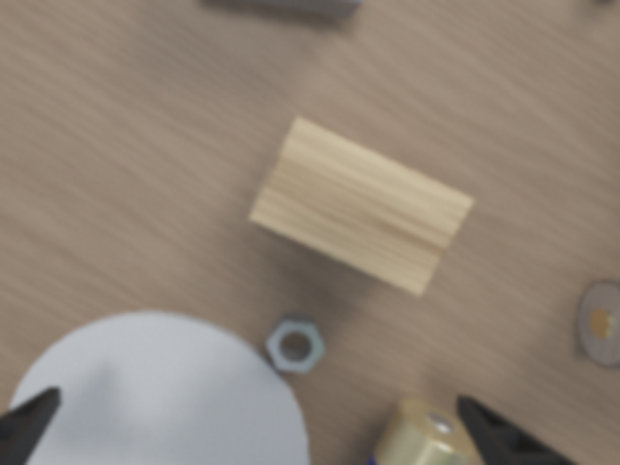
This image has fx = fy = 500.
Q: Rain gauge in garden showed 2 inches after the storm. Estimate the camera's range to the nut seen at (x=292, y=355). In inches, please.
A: Its depth is about 6 inches.
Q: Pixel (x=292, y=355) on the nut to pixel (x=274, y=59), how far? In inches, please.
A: Just about 4 inches.
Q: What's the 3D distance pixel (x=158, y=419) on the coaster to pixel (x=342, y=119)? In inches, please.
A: Estimated: 5 inches.
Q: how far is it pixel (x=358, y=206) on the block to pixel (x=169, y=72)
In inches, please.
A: Just about 3 inches.
